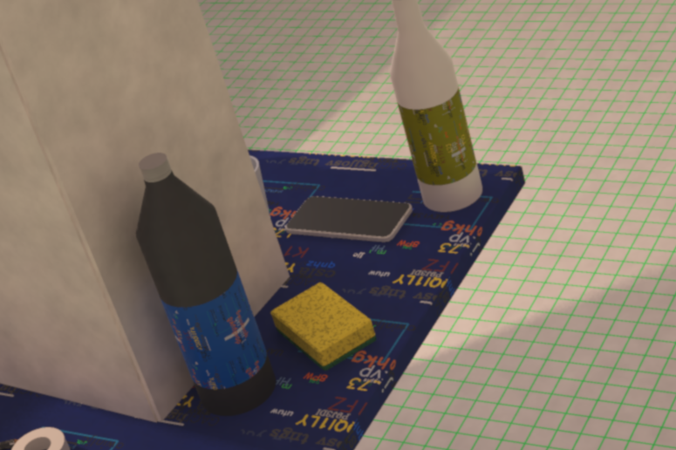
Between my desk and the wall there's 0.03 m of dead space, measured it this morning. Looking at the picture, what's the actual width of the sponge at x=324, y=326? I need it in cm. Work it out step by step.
Distance ≈ 180.6 cm
Opposite edges: (301, 351), (345, 300)
Size in the image = √((345 - 301)² + (351 - 300)²) = 67 px
Focal length ≈ 1590 px
Physical size = distance · size in the image / focal length = 180.6 · 67 / 1590 = 7.6 cm
